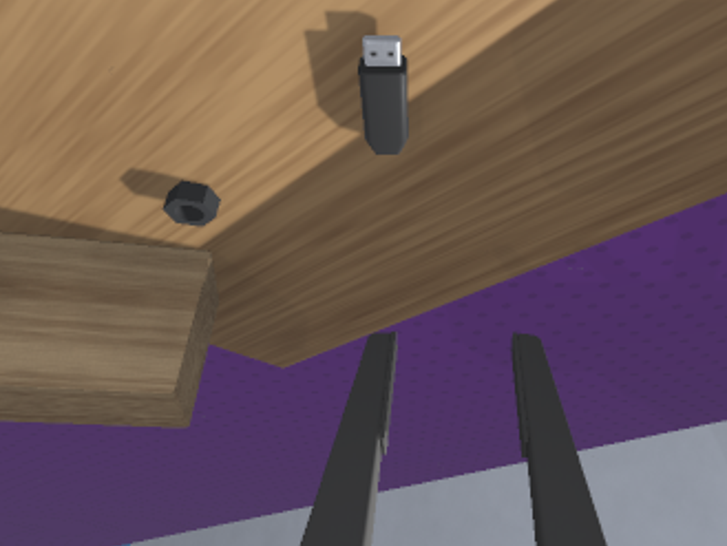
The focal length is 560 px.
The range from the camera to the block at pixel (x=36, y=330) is 184mm.
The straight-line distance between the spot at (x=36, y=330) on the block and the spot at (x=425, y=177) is 123mm.
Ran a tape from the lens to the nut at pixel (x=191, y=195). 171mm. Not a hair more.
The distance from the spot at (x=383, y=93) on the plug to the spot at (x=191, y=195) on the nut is 73mm.
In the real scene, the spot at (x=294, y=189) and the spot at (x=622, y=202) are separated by 104mm, point to point.
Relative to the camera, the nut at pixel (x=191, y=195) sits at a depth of 171mm.
